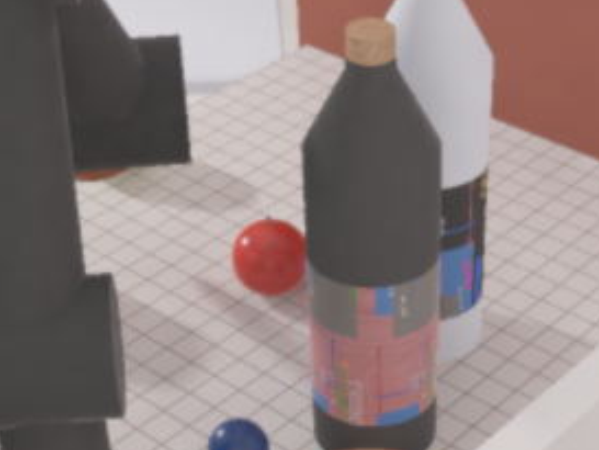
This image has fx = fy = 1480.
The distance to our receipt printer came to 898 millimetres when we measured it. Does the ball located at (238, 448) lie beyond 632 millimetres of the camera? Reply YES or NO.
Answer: YES
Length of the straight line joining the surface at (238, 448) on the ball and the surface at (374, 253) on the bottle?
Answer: 174 millimetres
